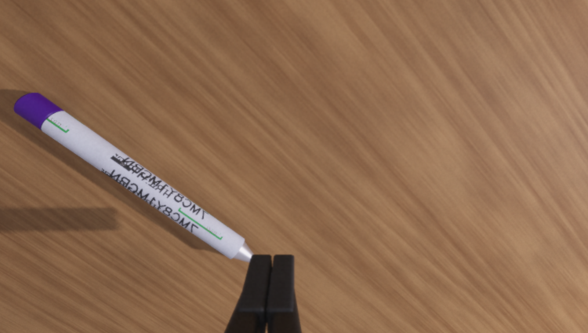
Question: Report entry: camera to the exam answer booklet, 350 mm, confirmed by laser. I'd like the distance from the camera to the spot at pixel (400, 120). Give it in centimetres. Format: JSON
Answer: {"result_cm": 13.9}

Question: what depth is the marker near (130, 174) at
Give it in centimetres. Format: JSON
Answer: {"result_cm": 13.5}

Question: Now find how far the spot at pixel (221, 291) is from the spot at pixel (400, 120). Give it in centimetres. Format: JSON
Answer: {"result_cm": 14.7}

